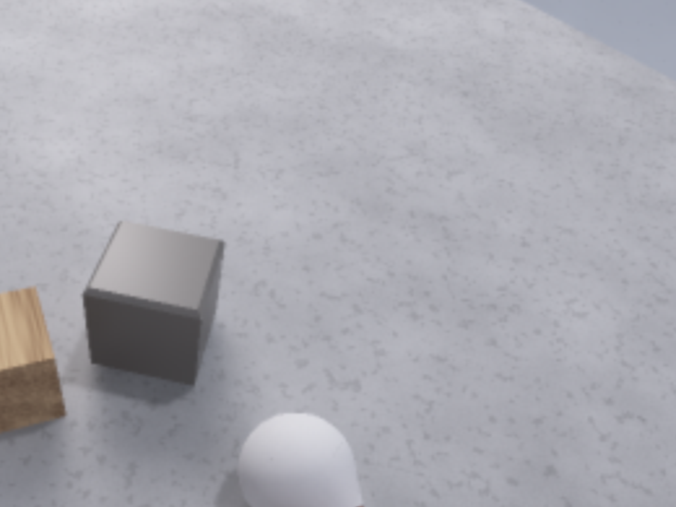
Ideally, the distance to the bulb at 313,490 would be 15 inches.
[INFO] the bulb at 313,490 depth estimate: 5 inches
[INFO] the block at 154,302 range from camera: 5 inches
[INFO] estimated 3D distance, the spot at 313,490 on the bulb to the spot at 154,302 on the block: 2 inches
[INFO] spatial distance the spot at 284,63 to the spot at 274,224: 5 inches
